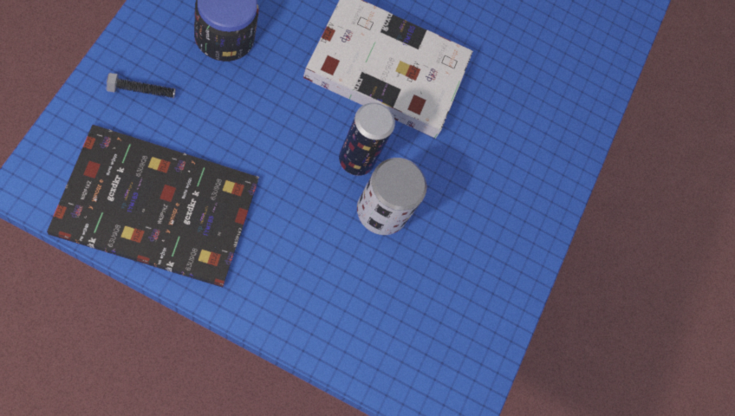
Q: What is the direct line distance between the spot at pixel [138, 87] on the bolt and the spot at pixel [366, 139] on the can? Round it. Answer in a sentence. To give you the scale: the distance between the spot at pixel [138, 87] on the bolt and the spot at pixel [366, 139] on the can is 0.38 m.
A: In the real scene, the spot at pixel [138, 87] on the bolt and the spot at pixel [366, 139] on the can are separated by 0.38 m, point to point.
